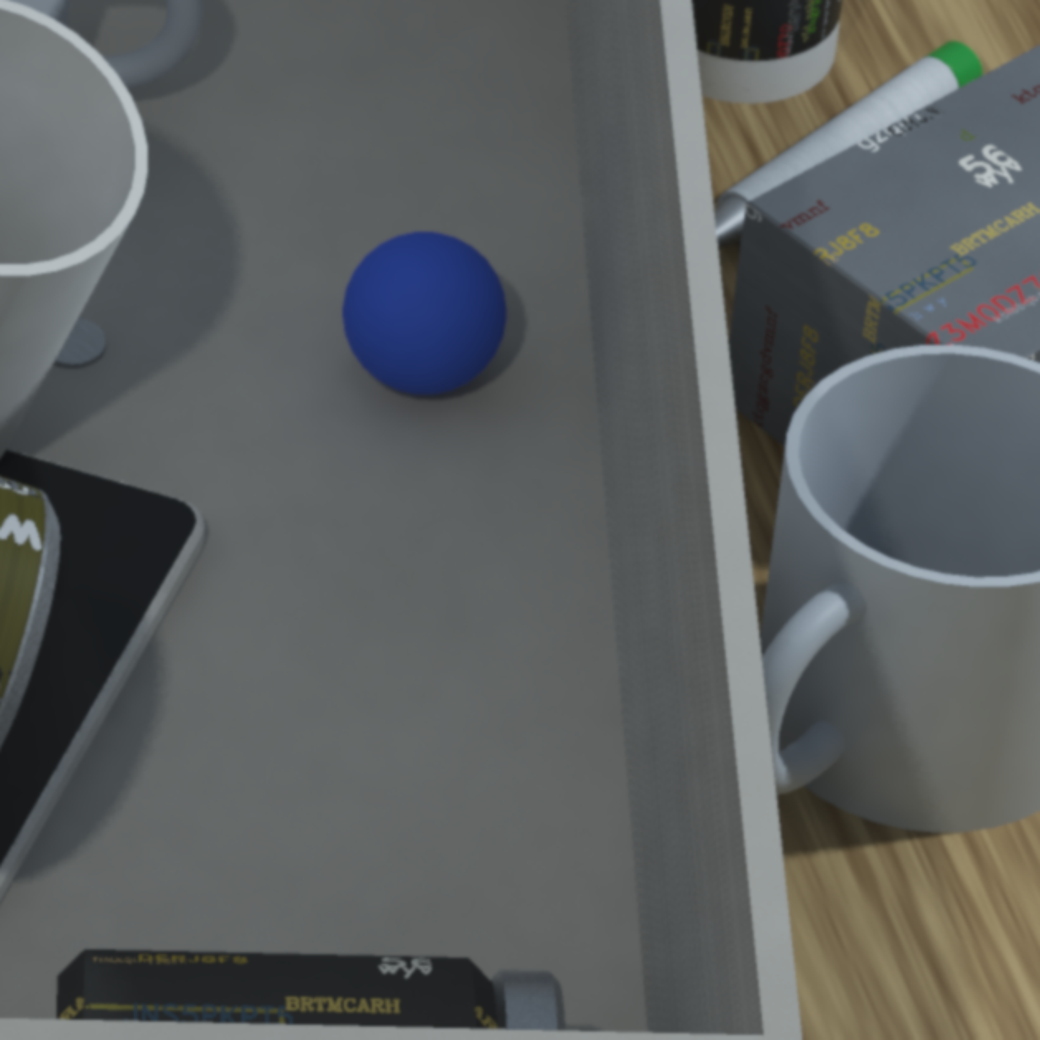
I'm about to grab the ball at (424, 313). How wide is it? approx. 0.04 metres
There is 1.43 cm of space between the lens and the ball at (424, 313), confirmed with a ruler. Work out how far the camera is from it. That 1.43 cm doesn't fit this picture. I'd estimate 1.43 metres.
